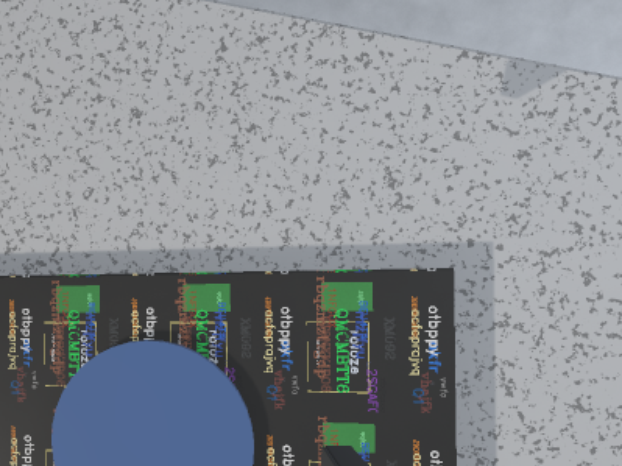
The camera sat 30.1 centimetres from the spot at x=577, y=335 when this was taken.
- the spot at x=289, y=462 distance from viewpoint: 27.4 centimetres
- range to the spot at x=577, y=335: 30.1 centimetres
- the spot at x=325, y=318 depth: 28.1 centimetres
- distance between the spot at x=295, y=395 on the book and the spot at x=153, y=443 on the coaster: 7.5 centimetres
